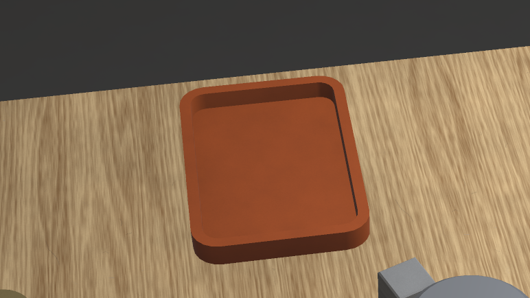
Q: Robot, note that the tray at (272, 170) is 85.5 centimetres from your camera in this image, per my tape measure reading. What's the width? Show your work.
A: Distance = 85.5 cm (as stated)
Edges: (186, 178), (358, 159)
Span in the image = sqrt((358 - 186)**2 + (178 - 159)**2) = 173 px
Focal length ~ 1480 px
Physical span = distance * span in the image / focal length = 85.5 * 173 / 1480 = 10.0 cm
